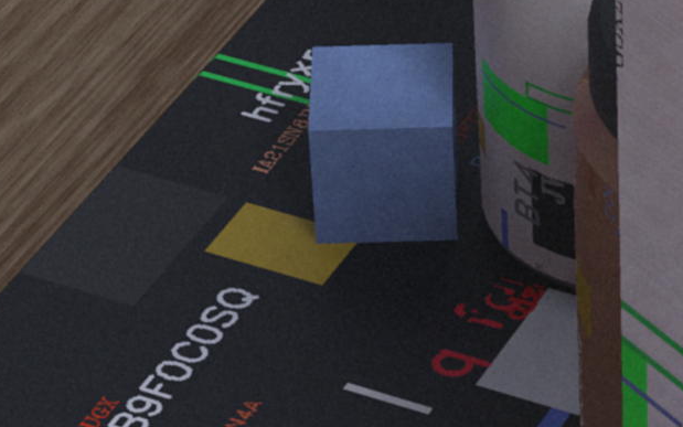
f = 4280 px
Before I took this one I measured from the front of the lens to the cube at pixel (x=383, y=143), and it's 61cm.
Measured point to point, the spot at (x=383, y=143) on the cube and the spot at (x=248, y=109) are 4.4cm apart.
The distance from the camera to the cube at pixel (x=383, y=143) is 61cm.
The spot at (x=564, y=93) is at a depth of 58.5cm.
